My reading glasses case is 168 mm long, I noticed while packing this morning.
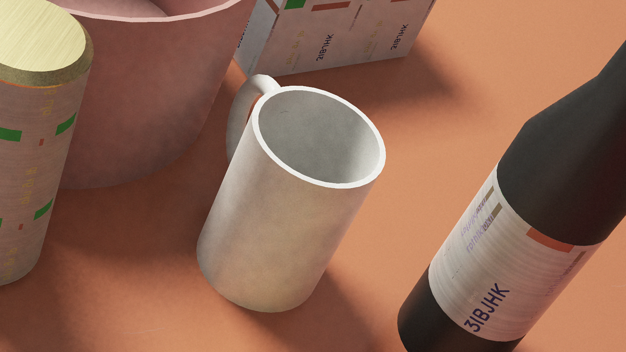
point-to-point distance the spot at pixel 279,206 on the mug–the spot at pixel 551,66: 375 mm
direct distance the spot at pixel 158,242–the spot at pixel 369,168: 116 mm
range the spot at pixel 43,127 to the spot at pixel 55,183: 47 mm
